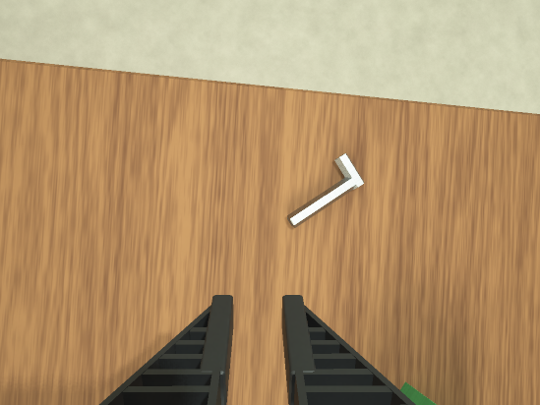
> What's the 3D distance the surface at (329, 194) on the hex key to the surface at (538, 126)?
~13.9 cm
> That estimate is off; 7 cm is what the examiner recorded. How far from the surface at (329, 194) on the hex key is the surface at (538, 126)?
From what you told me, 7 cm.
